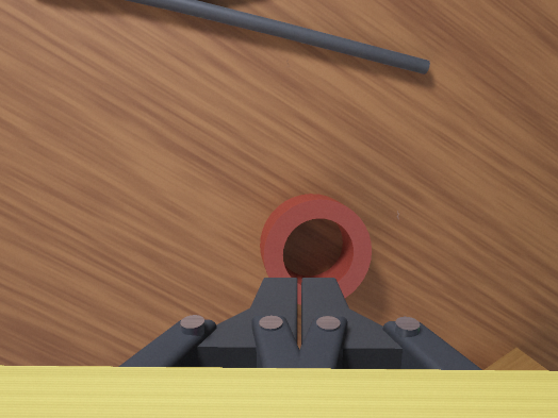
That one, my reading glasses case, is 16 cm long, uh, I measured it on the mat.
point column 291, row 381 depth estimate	6.3 cm
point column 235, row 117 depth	21.7 cm
